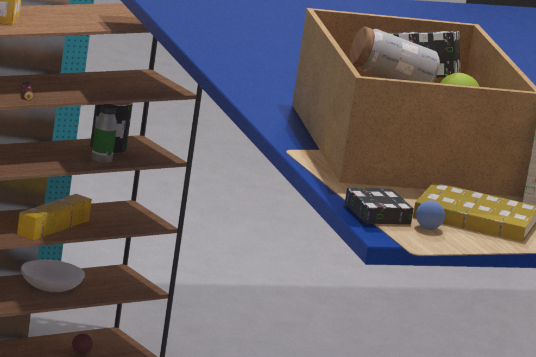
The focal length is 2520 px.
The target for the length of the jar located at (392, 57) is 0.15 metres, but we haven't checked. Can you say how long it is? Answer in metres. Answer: 0.14 m
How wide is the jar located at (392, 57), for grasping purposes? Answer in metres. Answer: 0.07 m
